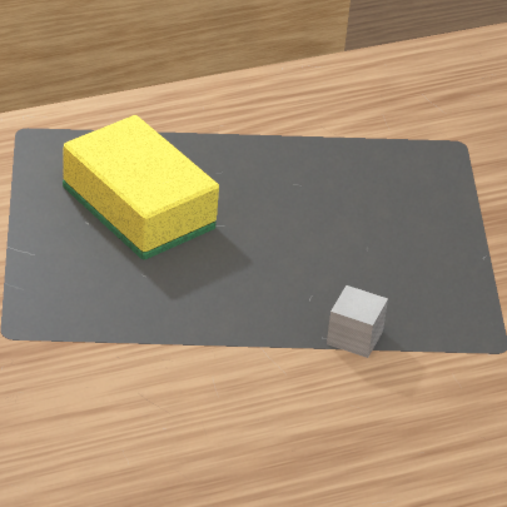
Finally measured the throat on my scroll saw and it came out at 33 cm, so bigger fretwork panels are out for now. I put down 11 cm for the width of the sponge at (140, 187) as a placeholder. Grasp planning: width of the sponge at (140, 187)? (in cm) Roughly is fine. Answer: 7 cm
